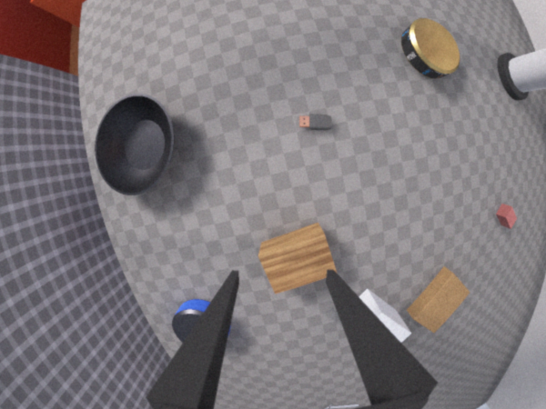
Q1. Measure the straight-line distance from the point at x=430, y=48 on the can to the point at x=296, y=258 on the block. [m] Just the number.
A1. 0.312

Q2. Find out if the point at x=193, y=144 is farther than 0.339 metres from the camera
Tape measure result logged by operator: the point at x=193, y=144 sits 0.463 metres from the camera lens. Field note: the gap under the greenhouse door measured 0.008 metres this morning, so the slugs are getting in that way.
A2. Yes

